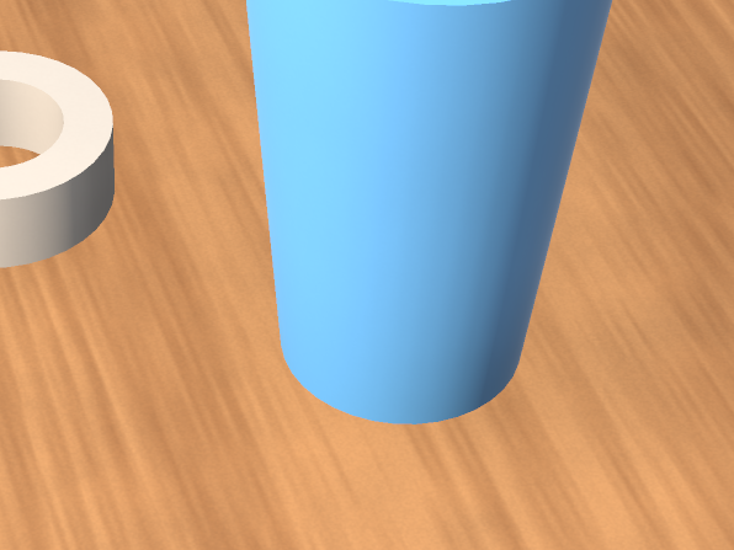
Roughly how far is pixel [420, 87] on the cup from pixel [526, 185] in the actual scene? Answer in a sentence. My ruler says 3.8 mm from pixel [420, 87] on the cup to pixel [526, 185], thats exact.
About 3.8 cm, going by the photo. Is 3.8 mm a typo?
